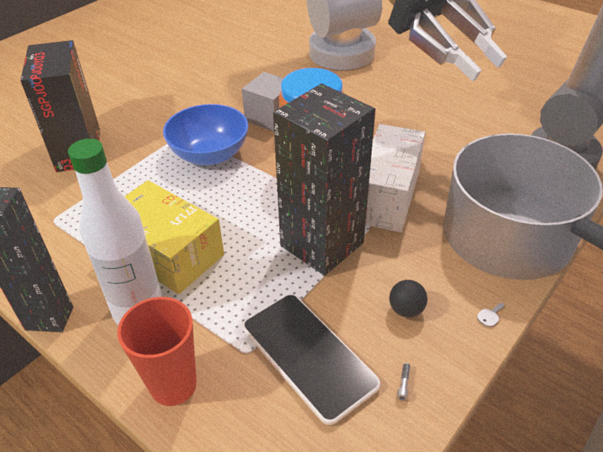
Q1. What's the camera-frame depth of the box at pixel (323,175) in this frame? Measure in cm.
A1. 61.3 cm

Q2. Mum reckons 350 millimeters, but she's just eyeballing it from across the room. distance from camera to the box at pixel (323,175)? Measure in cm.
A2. 61.3 cm

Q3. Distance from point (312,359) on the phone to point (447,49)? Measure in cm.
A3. 40.8 cm

